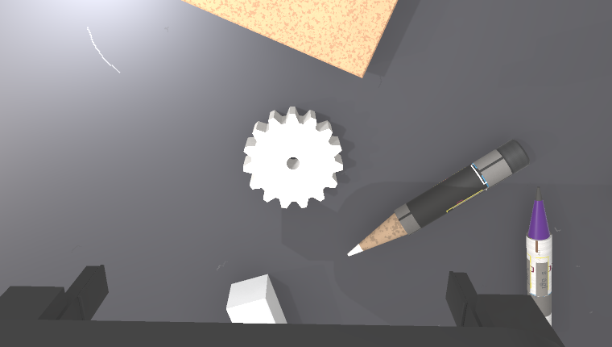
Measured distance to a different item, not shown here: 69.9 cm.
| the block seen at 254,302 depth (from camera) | 26.4 cm |
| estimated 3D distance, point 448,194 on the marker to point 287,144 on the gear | 8.8 cm |
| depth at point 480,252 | 28.4 cm |
